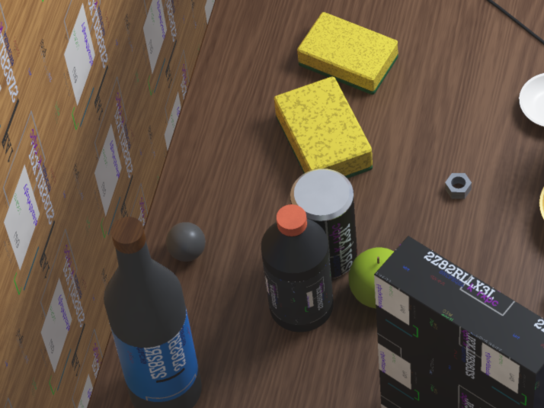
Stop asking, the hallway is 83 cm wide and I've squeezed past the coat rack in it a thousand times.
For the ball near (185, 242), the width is 4 cm.
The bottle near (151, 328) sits 193 cm from the camera.
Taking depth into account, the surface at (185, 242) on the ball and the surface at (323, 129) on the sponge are 21 cm apart.
